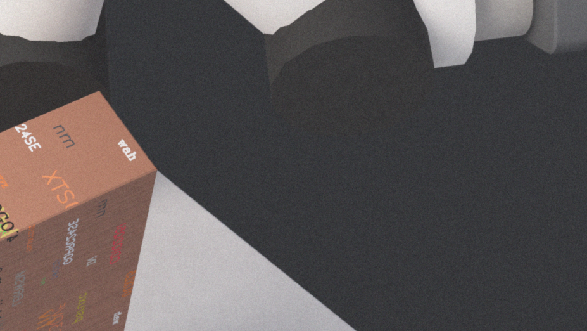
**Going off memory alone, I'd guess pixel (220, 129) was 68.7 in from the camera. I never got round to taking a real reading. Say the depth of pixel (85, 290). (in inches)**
37.5 in

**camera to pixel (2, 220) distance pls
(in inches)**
33.9 in

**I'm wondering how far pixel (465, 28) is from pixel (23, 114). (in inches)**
10.7 in

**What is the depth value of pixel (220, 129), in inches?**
95.9 in

